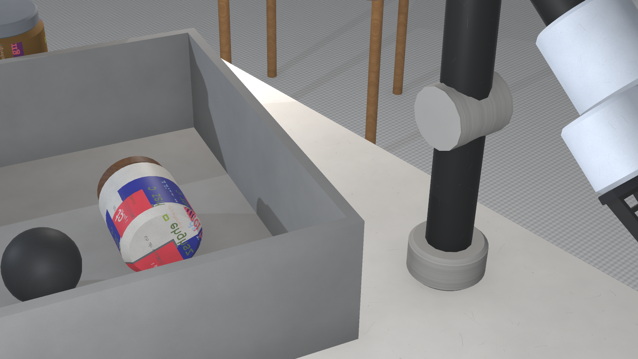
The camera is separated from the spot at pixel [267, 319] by 28 inches.
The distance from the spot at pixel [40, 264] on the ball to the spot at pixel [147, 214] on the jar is 4 inches.
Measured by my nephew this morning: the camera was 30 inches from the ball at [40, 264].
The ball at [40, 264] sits 30 inches from the camera.
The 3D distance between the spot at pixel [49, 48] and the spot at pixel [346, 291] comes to 94 inches.
